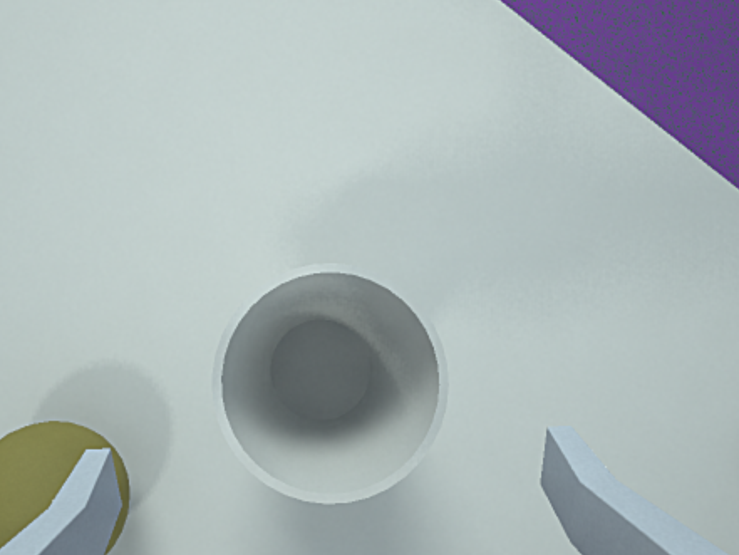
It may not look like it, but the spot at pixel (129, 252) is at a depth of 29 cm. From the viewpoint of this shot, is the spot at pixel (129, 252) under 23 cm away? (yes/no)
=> no
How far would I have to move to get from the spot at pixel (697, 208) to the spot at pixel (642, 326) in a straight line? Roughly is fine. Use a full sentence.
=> From the spot at pixel (697, 208) to the spot at pixel (642, 326) it is 7 cm.
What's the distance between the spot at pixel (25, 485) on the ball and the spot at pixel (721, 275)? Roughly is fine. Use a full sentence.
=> The direct distance between the spot at pixel (25, 485) on the ball and the spot at pixel (721, 275) works out to 33 cm.
